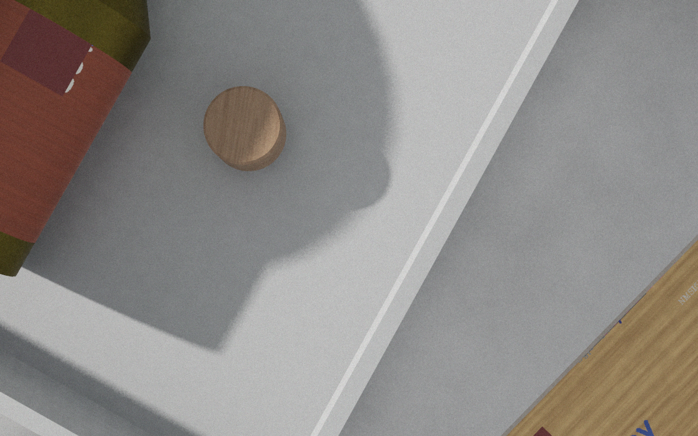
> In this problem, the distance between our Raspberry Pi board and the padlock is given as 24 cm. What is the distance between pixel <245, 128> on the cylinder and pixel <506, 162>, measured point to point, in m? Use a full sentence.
The segment joining pixel <245, 128> on the cylinder and pixel <506, 162> has a length of 0.112 m.
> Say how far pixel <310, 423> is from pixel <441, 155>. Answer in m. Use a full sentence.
Going straight from pixel <310, 423> to pixel <441, 155> covers 0.123 m.
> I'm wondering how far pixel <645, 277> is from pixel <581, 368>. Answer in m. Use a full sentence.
The distance from pixel <581, 368> to pixel <645, 277> is 0.833 m.
